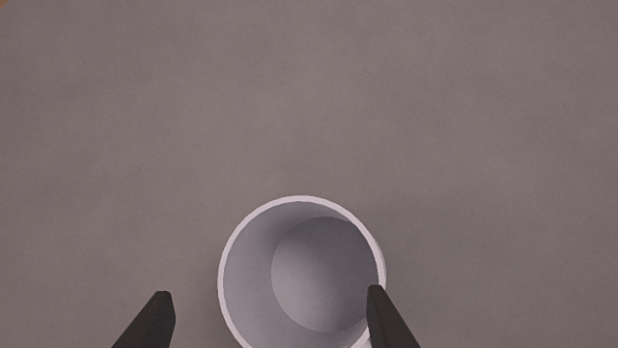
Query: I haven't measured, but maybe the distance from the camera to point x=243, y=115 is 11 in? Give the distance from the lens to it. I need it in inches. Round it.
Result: 13
